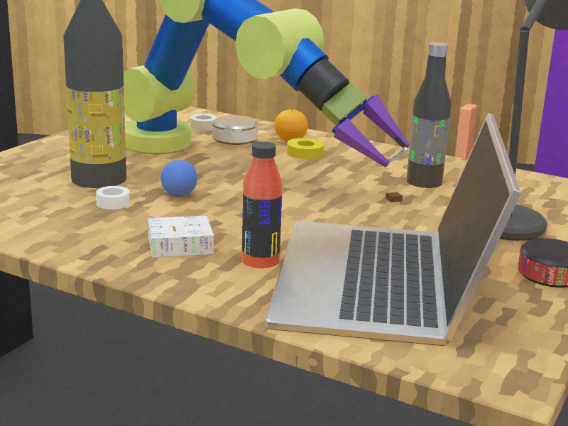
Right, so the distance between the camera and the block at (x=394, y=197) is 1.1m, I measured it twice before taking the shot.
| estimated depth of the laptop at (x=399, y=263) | 0.908m |
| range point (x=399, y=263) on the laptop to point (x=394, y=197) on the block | 0.206m |
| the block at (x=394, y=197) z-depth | 1.1m |
